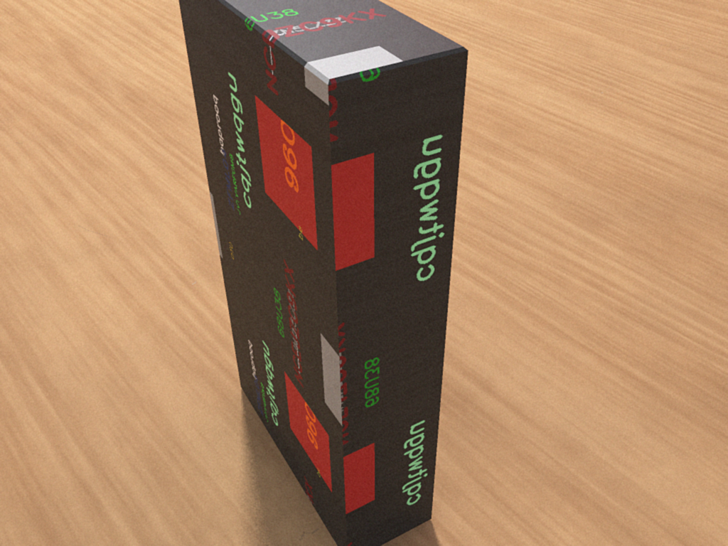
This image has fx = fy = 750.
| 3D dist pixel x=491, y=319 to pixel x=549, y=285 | 0.04 meters |
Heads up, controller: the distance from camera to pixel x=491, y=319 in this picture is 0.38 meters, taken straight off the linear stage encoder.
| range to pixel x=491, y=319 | 0.38 meters |
